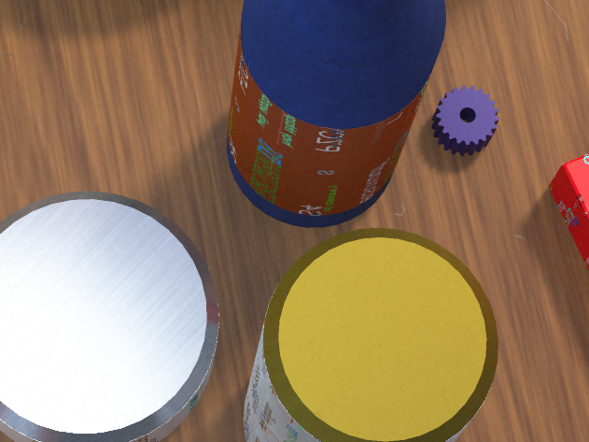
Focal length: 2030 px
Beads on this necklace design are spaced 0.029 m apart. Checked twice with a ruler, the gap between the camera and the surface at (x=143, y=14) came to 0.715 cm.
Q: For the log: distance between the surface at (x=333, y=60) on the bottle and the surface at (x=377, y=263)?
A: It's about 0.058 m.
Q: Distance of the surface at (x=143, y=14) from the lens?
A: About 0.715 m, going by the photo. Is 0.715 cm a typo?
